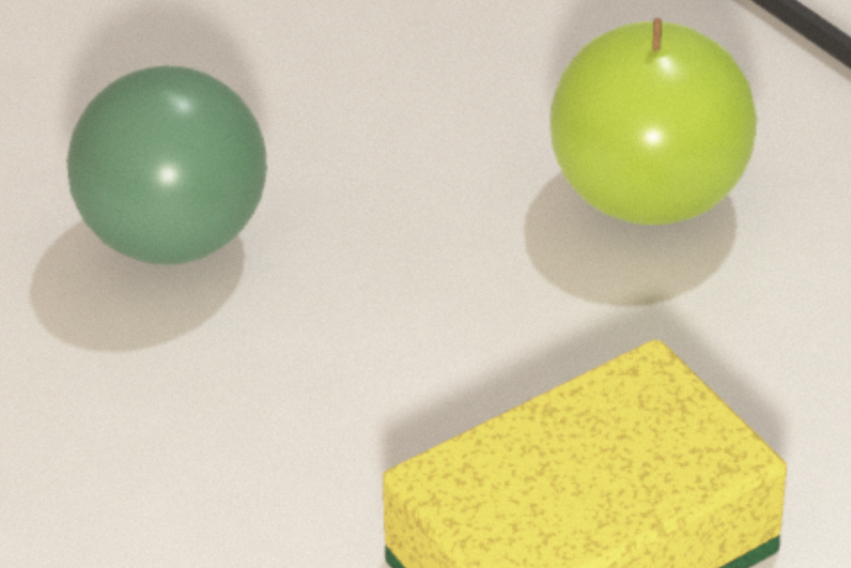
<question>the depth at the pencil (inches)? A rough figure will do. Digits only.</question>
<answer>37</answer>
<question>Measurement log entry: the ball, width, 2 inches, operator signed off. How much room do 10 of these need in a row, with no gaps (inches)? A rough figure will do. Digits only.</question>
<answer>20</answer>
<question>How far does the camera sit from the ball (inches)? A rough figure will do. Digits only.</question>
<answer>30</answer>
